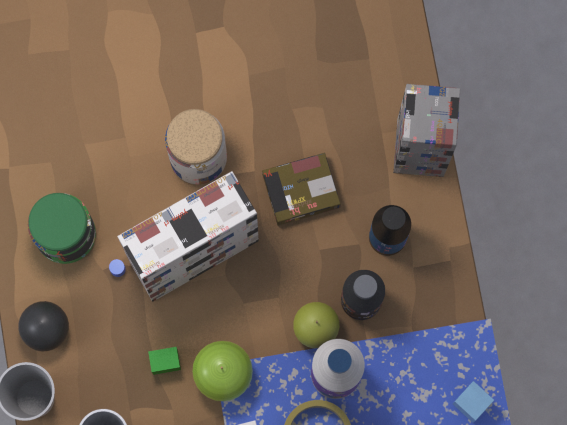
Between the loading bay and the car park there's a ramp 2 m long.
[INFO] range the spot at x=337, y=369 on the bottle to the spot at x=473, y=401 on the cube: 0.22 m
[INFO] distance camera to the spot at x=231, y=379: 2.5 m
